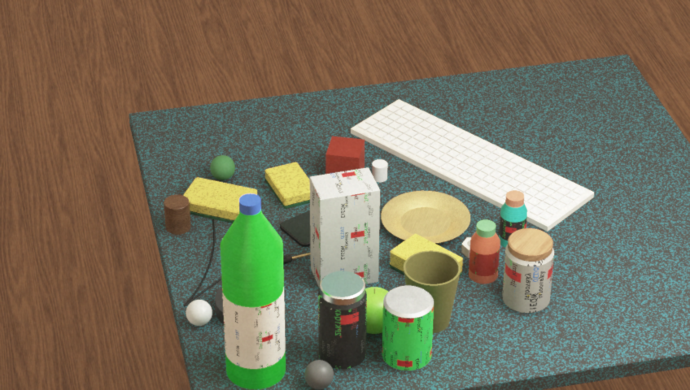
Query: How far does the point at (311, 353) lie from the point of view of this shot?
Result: 8.6 ft
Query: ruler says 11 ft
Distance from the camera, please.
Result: 11 ft
